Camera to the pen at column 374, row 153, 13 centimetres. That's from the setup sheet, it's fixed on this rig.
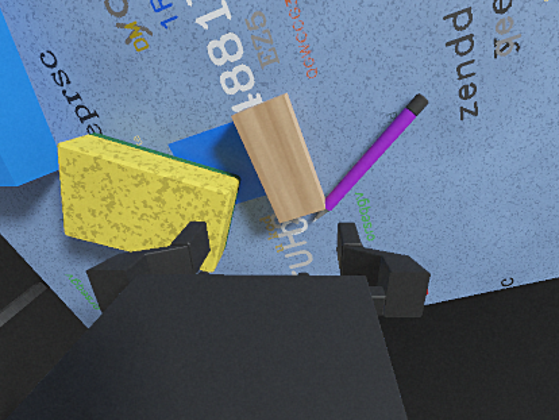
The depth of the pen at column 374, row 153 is 13 centimetres.
